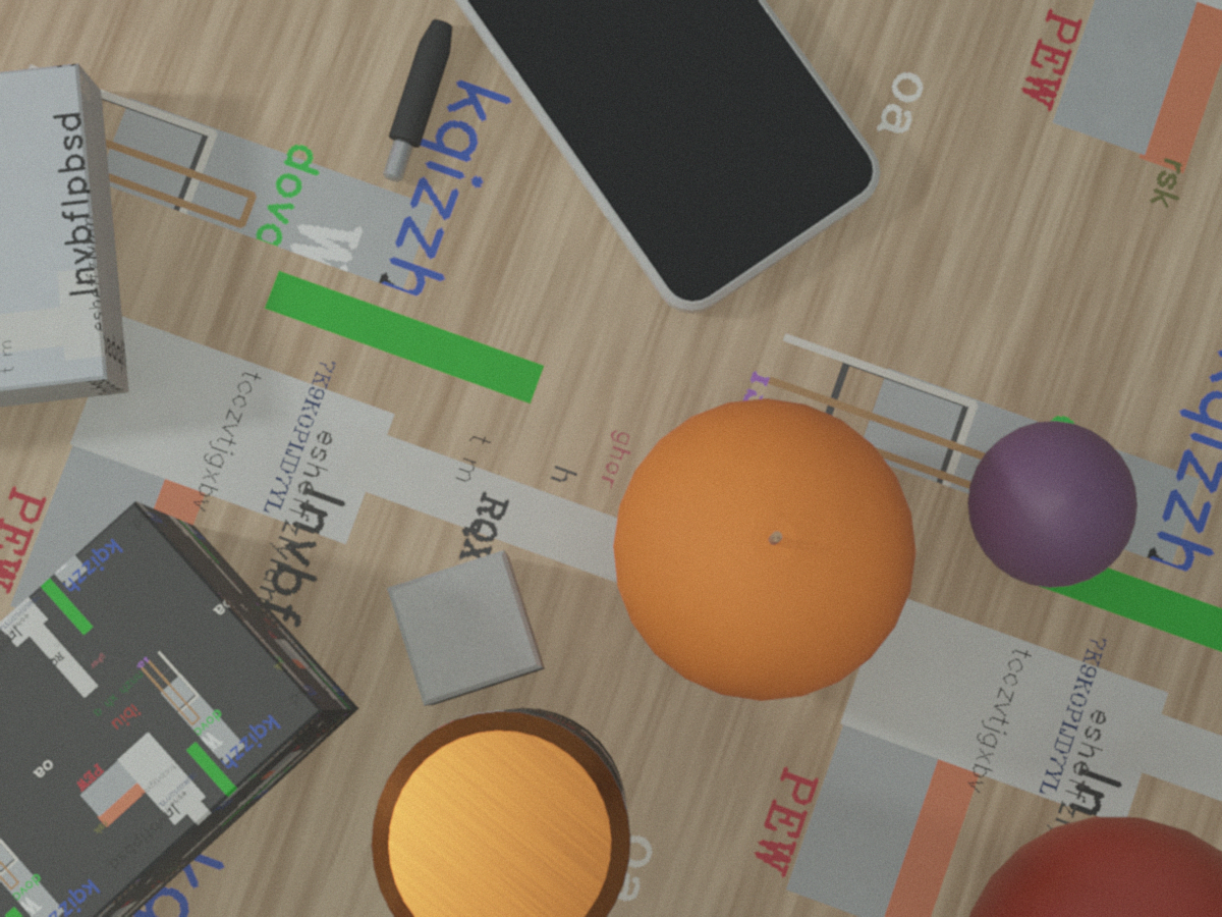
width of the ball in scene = 4 cm
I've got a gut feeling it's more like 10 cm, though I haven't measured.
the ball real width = 4 cm
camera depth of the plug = 59 cm
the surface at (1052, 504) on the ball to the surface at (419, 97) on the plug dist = 20 cm
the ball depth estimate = 54 cm
